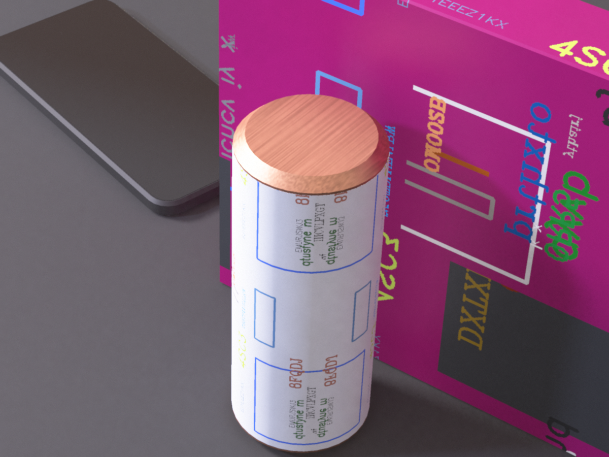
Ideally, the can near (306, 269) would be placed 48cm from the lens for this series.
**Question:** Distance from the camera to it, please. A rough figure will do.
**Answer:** around 57cm

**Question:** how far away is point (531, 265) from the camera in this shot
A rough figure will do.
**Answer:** around 60cm

